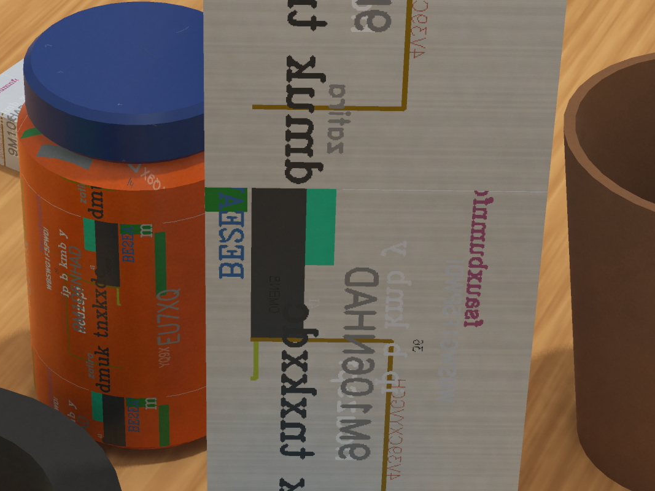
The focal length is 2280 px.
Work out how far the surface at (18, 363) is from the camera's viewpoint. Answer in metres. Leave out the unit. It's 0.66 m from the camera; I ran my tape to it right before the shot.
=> 0.66
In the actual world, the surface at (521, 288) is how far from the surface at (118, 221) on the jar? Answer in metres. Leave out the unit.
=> 0.138
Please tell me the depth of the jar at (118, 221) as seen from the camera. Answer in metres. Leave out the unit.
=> 0.578
